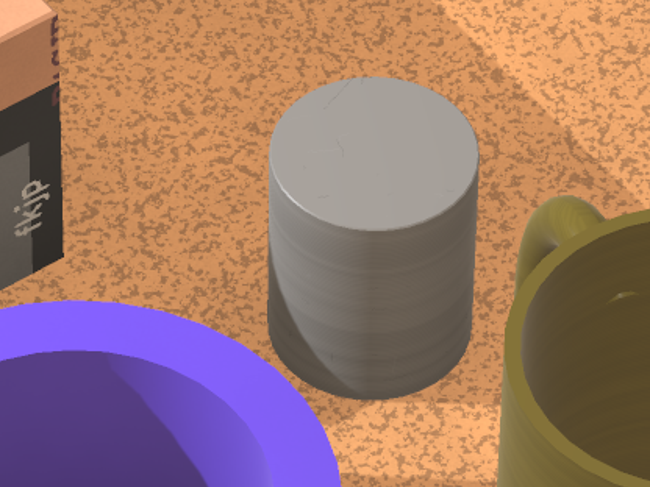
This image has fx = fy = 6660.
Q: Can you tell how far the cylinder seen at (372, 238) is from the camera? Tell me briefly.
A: About 1.29 meters.
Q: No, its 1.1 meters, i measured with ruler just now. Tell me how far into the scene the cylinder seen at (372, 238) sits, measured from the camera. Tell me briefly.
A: The stated value is 1.1 meters.
